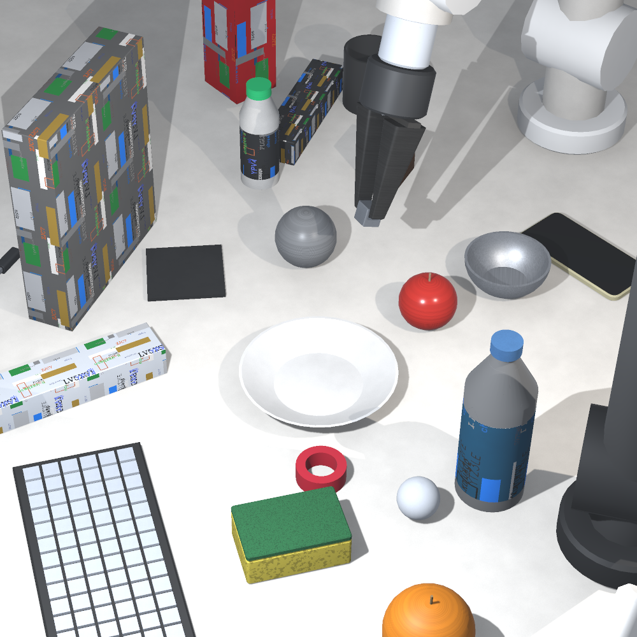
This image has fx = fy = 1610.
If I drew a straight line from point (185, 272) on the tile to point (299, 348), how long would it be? They're about 0.18 meters apart.
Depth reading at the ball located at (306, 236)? About 1.81 meters.
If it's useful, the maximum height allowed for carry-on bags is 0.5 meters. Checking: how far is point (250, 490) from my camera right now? 1.61 meters or so.
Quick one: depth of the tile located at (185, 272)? I'd estimate 1.84 meters.
